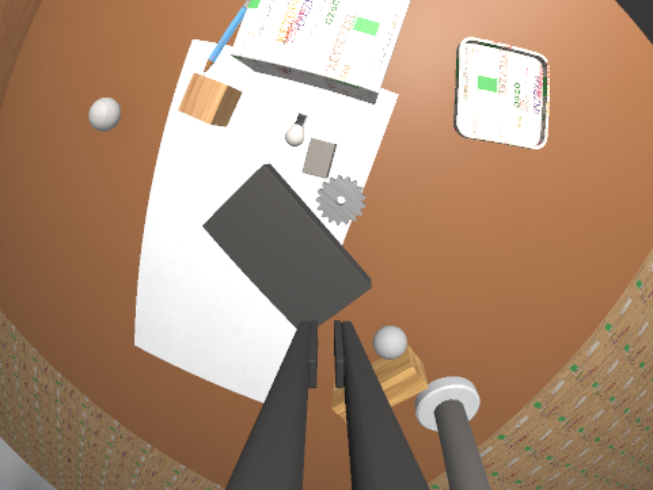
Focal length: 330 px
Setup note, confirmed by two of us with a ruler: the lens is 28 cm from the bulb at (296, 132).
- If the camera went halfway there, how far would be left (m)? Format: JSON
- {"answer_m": 0.14}
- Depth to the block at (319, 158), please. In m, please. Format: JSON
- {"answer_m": 0.279}
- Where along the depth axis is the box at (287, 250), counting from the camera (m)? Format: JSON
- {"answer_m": 0.302}
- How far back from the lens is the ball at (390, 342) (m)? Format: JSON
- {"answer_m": 0.309}
